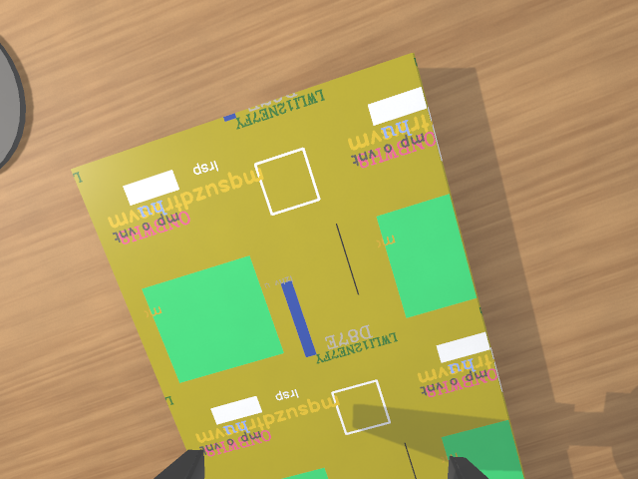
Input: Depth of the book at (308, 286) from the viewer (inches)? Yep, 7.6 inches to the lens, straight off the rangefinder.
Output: 7.6 inches.
